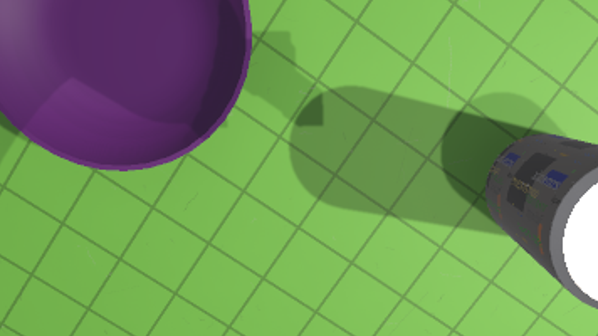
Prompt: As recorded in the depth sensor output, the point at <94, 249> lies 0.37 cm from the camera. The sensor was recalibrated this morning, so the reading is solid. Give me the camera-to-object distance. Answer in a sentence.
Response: Roughly 0.366 m. The 0.37 cm figure must have the wrong number or unit.

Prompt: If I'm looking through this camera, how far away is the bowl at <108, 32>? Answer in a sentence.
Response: It's about 0.343 m away.

